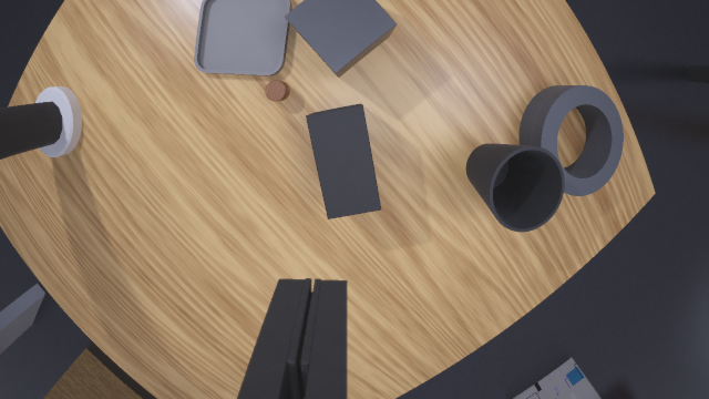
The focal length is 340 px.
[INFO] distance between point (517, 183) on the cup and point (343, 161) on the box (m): 0.179
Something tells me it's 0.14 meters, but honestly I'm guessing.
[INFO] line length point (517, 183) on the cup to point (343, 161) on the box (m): 0.179
